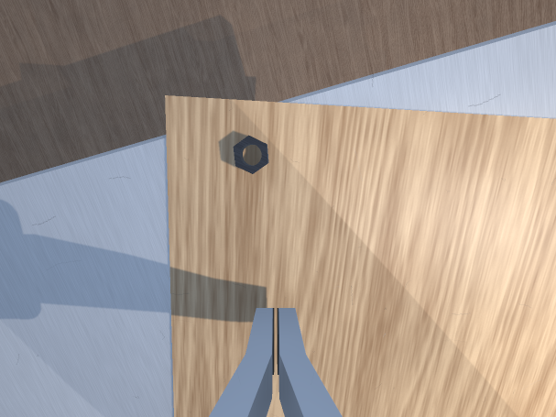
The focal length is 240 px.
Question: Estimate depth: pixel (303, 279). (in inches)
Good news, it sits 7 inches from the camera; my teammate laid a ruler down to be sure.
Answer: 7 inches

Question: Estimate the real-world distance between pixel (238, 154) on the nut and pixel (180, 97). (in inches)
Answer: 2 inches

